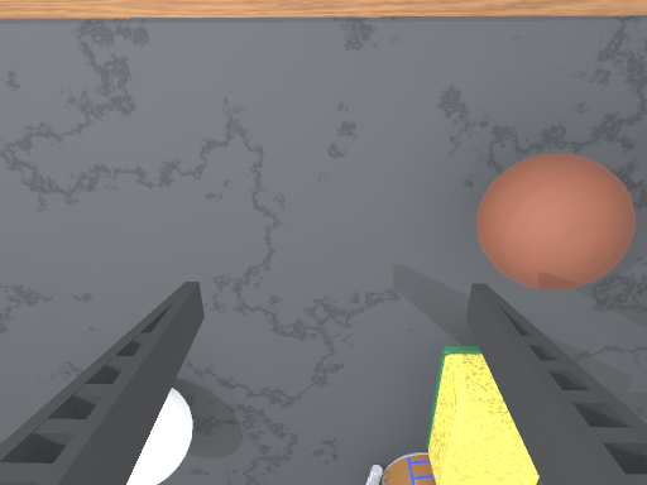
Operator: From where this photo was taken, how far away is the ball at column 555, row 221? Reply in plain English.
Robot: The ball at column 555, row 221 has a depth from the camera of 13.9 cm.
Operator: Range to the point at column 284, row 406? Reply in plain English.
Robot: The range from the camera to the point at column 284, row 406 is 25.2 cm.
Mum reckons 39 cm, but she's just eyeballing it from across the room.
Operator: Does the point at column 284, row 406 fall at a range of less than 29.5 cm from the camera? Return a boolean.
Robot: True
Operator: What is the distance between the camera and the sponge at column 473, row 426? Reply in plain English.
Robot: The distance between the lens and the sponge at column 473, row 426 is 20.5 cm.
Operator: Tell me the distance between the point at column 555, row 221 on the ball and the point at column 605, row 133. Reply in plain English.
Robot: Between the point at column 555, row 221 on the ball and the point at column 605, row 133, the distance is 7.1 cm.
